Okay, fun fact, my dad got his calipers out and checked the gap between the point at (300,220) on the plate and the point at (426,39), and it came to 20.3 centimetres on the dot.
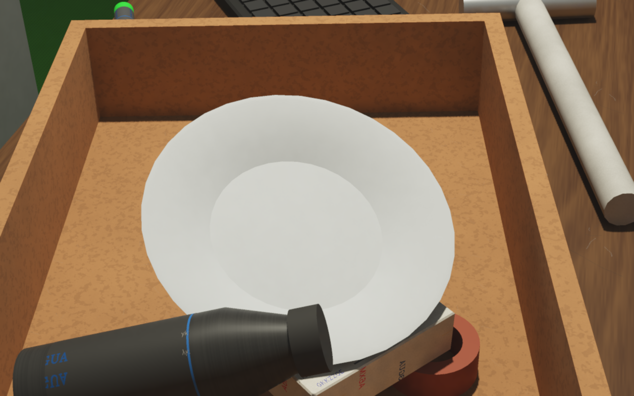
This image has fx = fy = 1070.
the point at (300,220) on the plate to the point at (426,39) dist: 20.3 centimetres.
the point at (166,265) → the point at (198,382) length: 6.6 centimetres.
